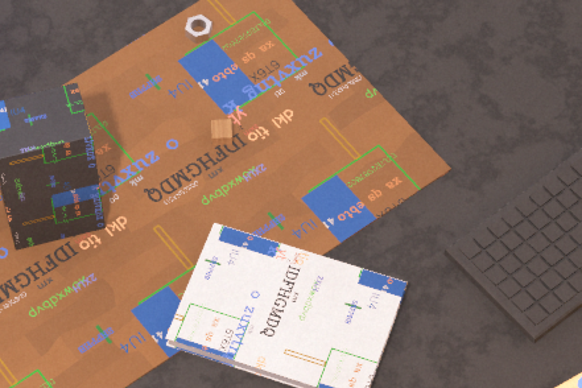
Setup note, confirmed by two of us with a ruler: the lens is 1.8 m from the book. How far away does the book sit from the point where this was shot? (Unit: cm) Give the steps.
Depth = 180.0 cm (from the question)
Answer: 180.0 cm
